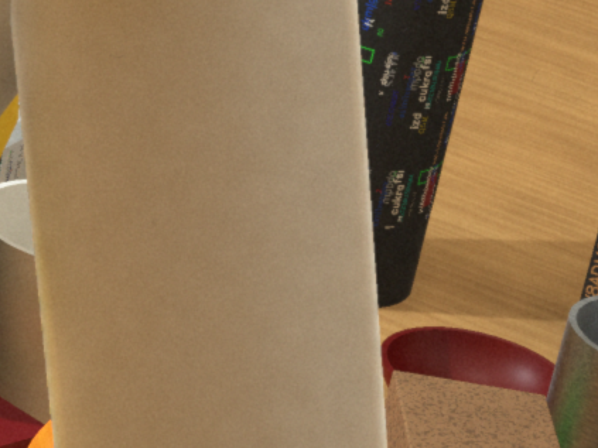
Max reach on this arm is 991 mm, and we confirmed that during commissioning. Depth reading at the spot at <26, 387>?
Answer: 1524 mm
